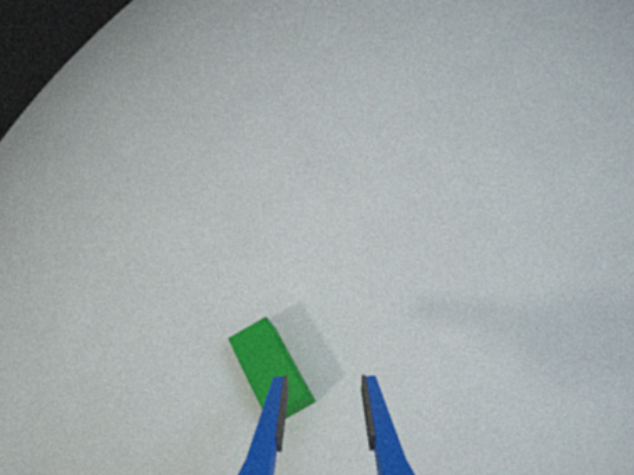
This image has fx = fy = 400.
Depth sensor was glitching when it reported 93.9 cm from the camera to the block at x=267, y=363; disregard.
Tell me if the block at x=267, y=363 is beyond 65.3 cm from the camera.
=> nope
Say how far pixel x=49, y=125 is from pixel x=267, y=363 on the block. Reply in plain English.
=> A straight line from pixel x=267, y=363 on the block to pixel x=49, y=125 would be 44.8 cm long.
